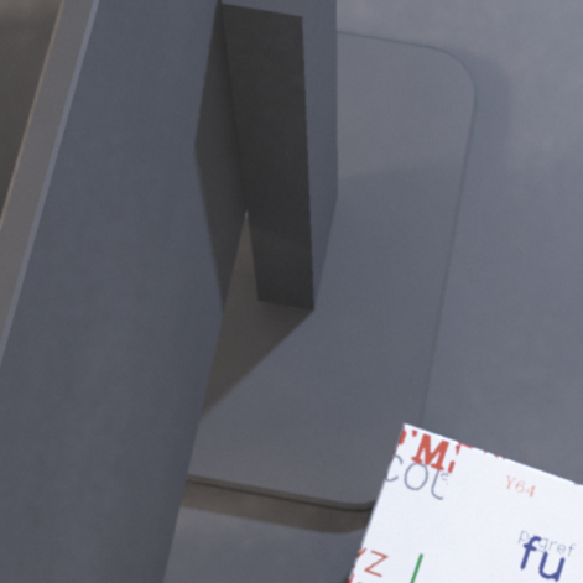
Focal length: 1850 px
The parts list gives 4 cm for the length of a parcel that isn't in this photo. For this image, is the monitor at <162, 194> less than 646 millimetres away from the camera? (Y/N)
Y

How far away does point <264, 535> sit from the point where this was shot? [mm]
786

